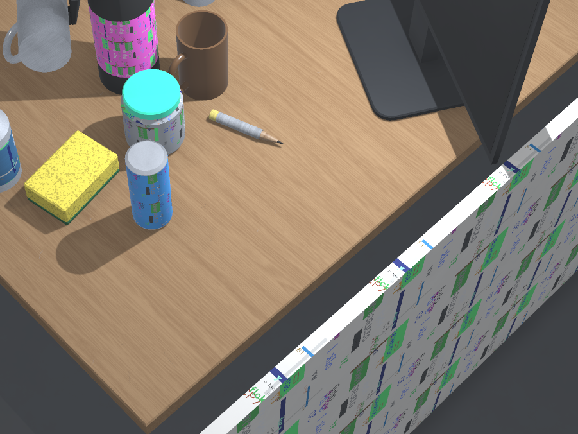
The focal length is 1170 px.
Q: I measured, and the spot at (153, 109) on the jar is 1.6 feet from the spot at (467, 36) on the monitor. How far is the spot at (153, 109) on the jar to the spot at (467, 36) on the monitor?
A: 1.6 feet
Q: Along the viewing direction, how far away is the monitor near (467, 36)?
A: 5.7 feet
